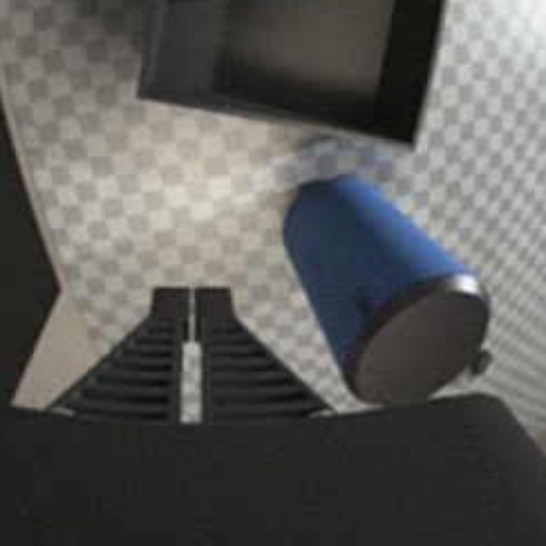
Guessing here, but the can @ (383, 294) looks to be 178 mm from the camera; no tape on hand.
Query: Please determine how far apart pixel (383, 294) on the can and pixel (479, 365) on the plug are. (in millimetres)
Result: Approx. 266 mm.
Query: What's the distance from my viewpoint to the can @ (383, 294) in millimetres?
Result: Approx. 152 mm.
